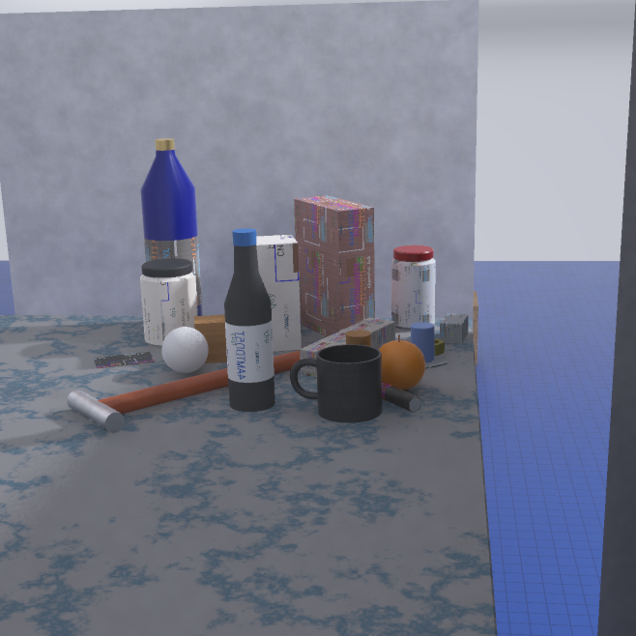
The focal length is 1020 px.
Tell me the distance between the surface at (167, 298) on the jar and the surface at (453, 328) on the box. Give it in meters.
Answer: 0.44 metres
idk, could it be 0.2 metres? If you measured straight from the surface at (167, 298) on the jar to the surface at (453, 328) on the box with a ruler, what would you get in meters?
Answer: 0.44 metres
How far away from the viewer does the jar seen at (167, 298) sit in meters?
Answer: 1.57 metres
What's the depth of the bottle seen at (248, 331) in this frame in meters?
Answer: 1.28 metres
